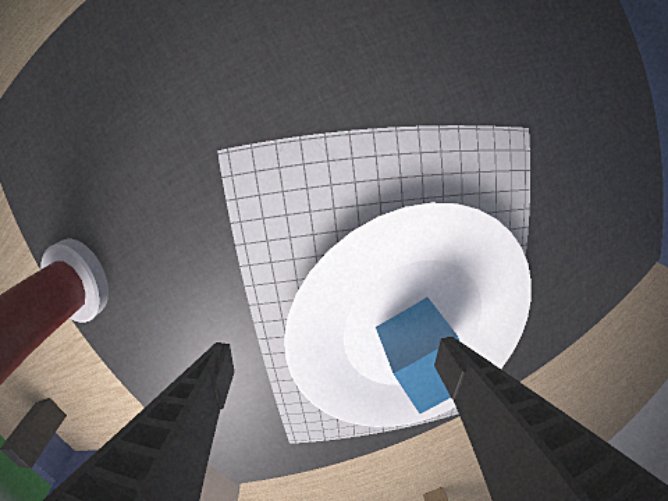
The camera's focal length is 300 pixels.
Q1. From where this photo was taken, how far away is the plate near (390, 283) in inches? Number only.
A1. 10.3

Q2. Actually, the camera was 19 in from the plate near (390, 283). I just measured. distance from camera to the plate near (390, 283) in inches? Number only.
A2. 19

